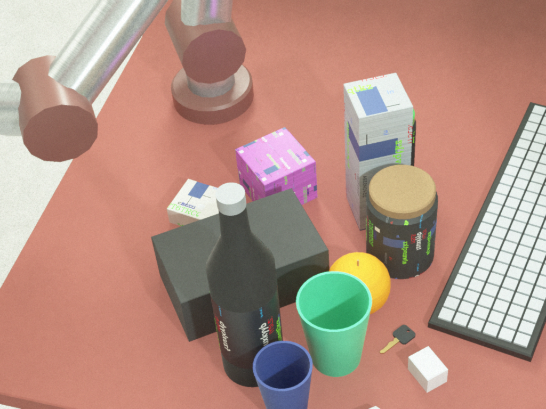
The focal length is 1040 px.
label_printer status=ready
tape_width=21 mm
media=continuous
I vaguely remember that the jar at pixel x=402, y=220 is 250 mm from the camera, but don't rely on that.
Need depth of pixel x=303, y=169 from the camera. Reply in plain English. I'd estimate 1389 mm.
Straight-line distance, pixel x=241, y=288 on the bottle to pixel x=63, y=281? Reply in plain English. Roughly 364 mm in a straight line.
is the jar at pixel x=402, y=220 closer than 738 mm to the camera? no
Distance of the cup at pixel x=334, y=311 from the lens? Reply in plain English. 1254 mm or so.
